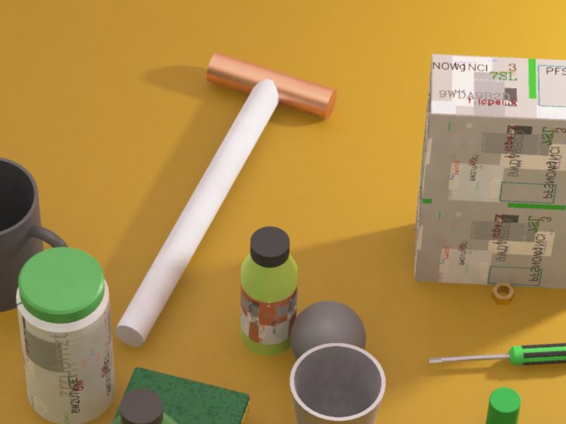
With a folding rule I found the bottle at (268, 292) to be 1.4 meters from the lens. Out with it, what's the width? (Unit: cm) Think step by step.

Depth: about 140.0 cm (your figure)
Edges: (240, 290), (296, 290)
Apparent span = 296 - 240 = 56 px
Focal length: about 2350 px
True span = depth * apparent span / focal length = 140.0 * 56 / 2350 = 3.3 cm
